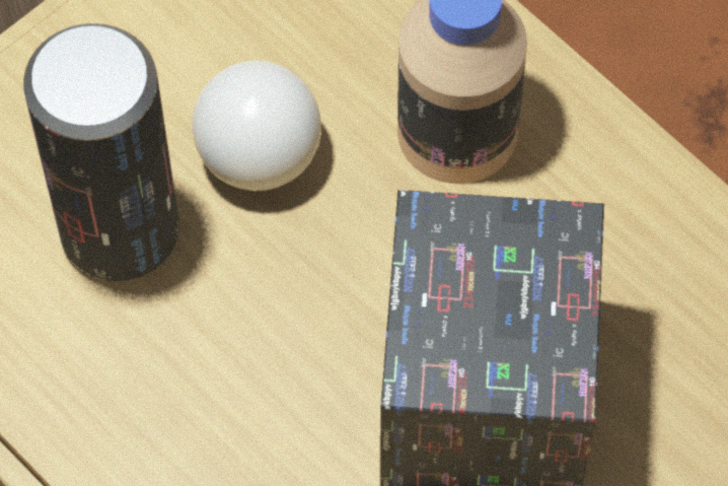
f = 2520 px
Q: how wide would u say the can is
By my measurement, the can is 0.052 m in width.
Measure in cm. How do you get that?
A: Actual size ≈ 5.2 cm, as given
Answer: 5.2 cm
